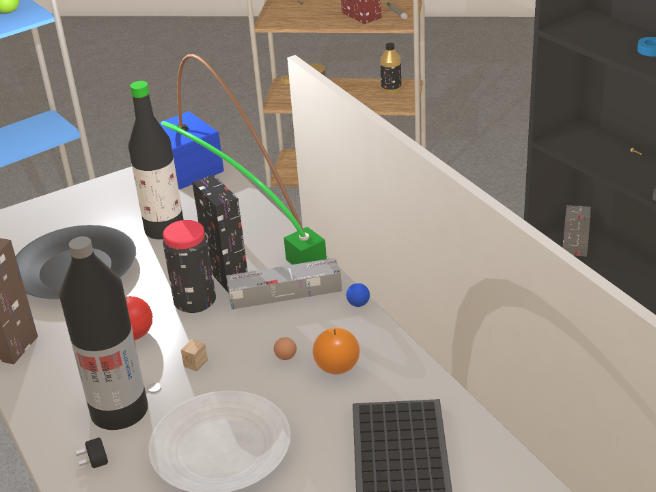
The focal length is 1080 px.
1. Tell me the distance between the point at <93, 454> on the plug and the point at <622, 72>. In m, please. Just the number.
1.63
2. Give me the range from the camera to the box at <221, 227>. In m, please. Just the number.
1.79
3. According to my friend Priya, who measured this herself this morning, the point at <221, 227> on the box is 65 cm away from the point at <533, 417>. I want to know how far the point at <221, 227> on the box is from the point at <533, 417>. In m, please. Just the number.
0.65
